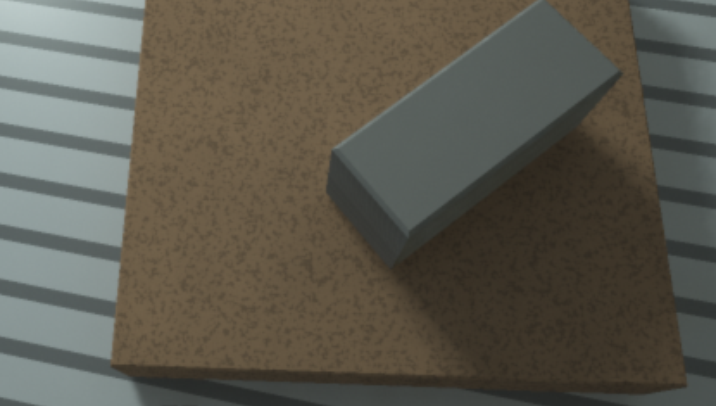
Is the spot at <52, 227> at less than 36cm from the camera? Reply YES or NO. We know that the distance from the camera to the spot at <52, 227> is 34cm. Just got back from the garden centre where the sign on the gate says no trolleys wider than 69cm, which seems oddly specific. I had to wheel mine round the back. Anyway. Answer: YES
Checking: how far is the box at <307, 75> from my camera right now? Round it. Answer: That's 33cm.
